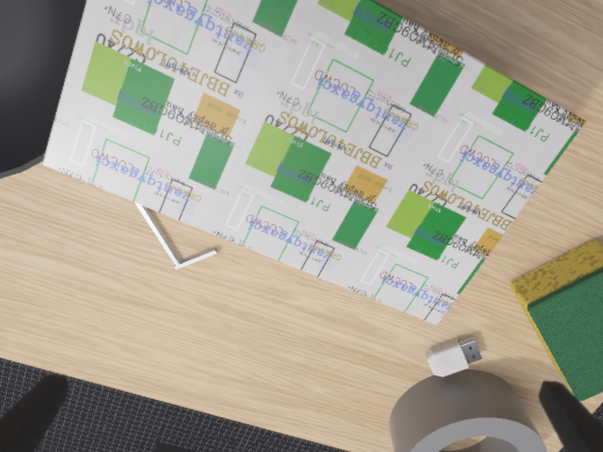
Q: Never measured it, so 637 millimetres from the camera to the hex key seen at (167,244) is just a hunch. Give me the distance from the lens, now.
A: 317 millimetres
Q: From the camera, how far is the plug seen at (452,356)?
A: 351 millimetres
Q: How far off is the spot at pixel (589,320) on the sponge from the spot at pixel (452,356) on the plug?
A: 98 millimetres
